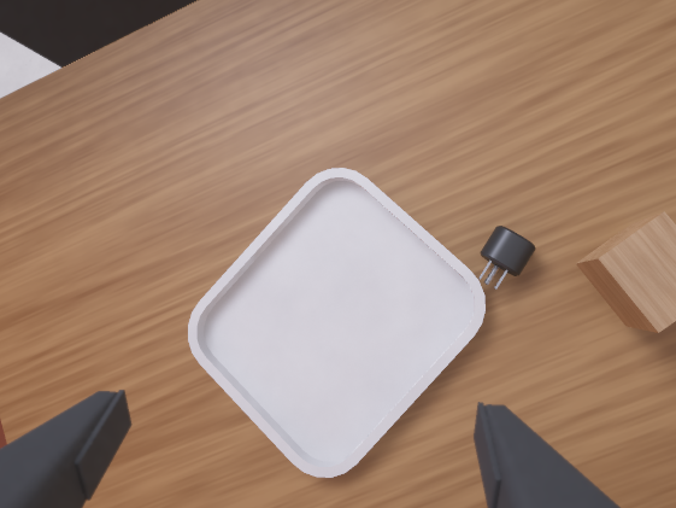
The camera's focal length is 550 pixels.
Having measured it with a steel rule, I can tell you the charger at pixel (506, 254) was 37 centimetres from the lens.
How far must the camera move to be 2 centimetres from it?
35 centimetres
